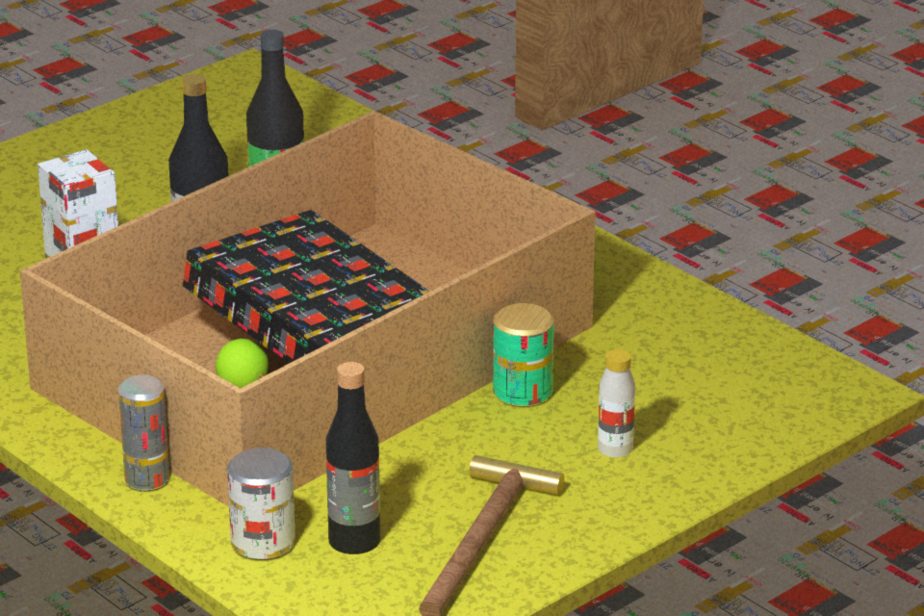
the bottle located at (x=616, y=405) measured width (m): 0.04
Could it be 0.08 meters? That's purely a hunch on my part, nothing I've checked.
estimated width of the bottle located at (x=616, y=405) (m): 0.04
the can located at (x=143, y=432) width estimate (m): 0.05
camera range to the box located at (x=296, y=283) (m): 3.68
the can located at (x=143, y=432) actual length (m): 0.14
